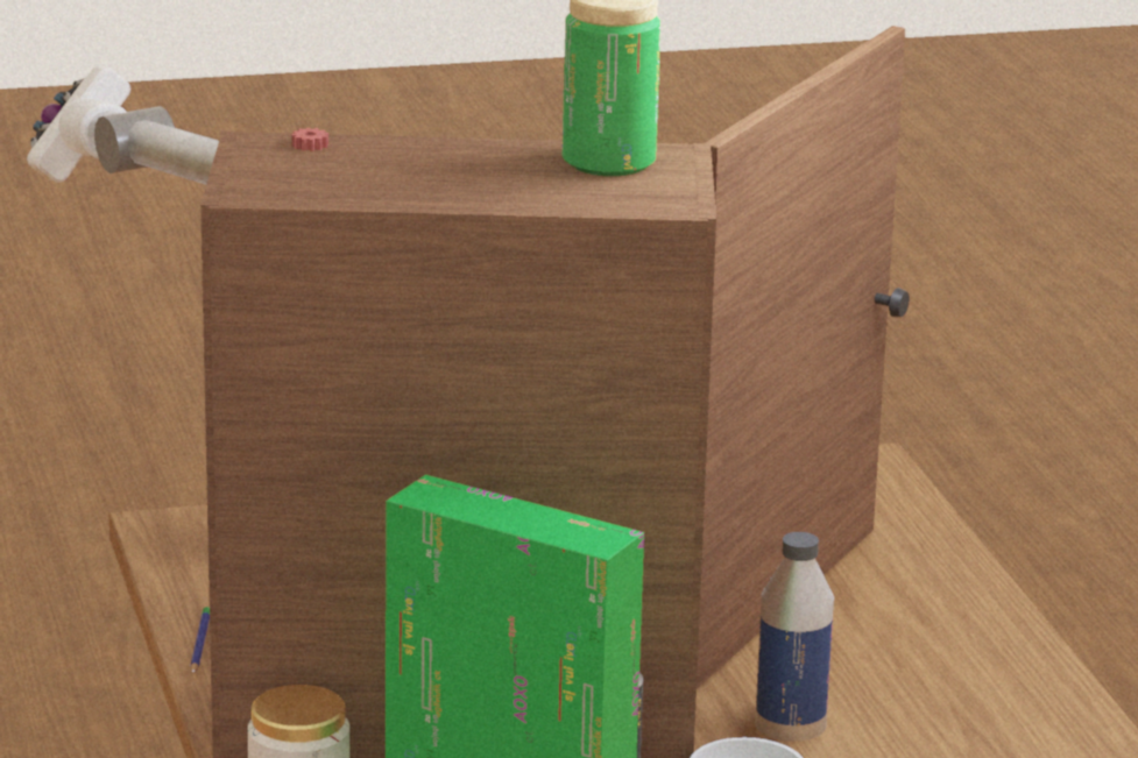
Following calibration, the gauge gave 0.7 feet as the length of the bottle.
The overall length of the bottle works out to 0.7 feet.
